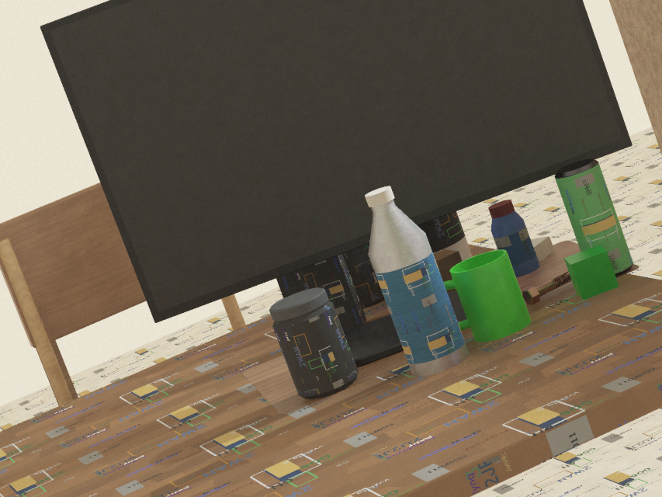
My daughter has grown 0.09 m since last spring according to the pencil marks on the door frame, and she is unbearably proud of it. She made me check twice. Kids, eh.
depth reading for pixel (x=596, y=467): 4.44 m
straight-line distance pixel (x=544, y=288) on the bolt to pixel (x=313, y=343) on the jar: 0.29 m
